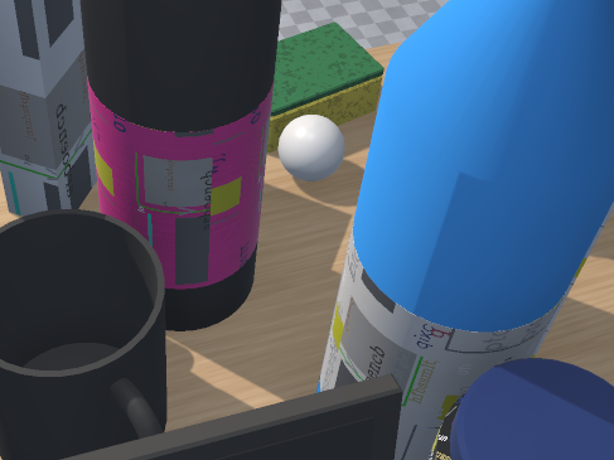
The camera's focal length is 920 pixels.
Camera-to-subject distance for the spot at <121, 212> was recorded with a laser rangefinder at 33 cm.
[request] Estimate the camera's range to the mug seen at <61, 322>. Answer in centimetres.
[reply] 35.1 cm
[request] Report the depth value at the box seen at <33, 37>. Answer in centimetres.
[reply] 32.3 cm
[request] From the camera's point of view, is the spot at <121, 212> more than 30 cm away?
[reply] yes
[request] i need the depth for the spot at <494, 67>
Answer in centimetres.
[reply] 20.4 cm
